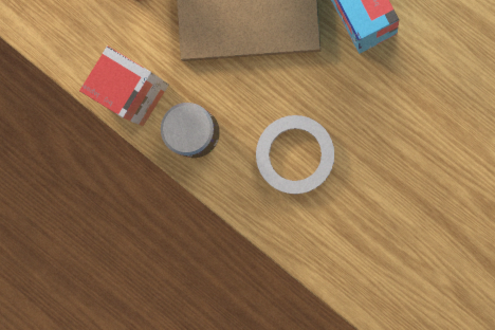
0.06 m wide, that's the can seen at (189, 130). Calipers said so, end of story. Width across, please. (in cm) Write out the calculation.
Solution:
Physical size = 6.0 cm (from the question)
There's nothing to calculate: the width is 6.0 cm.
